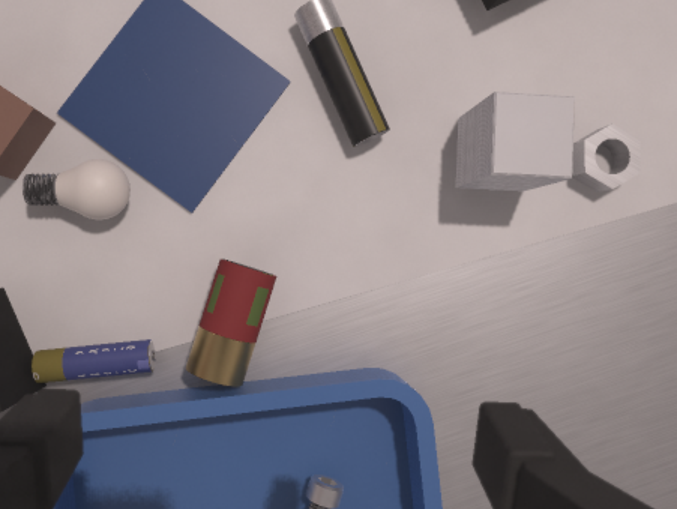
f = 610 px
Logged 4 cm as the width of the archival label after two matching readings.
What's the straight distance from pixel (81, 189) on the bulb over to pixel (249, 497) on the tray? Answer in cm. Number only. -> 15.4
